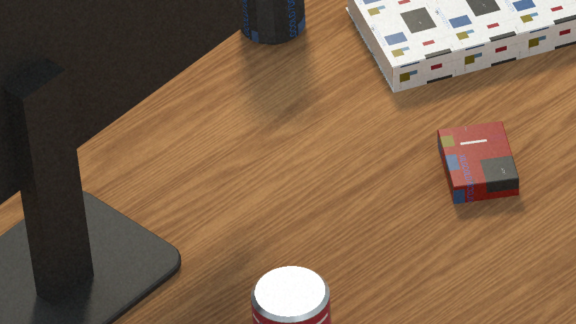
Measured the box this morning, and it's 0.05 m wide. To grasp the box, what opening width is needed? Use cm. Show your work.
Real span ≈ 5.0 cm (given)
So the width is 5.0 cm.
